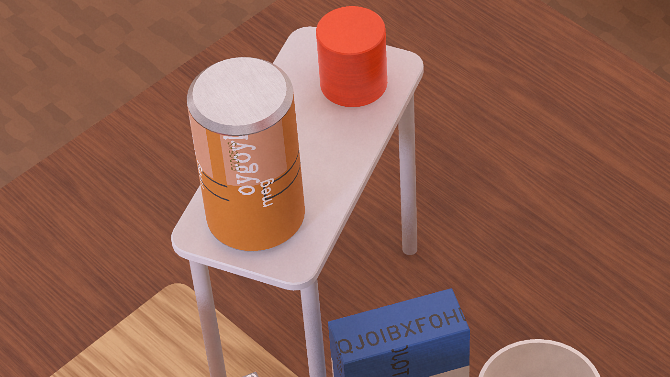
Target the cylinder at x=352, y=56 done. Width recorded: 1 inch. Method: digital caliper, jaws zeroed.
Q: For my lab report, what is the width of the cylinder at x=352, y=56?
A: 1 inch
